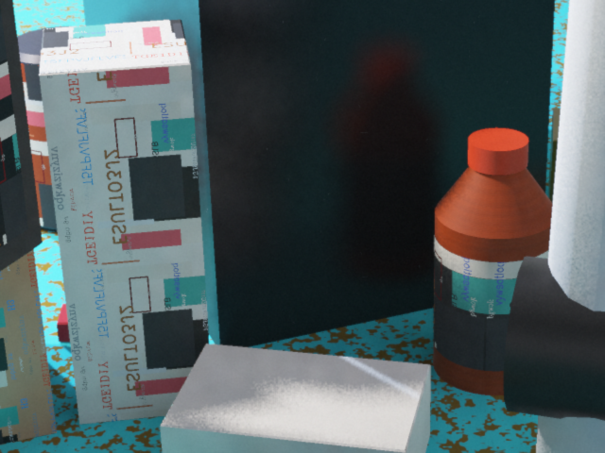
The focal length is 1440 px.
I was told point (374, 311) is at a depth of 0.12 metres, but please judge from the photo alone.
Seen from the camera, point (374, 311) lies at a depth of 0.823 metres.
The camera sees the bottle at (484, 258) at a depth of 0.717 metres.
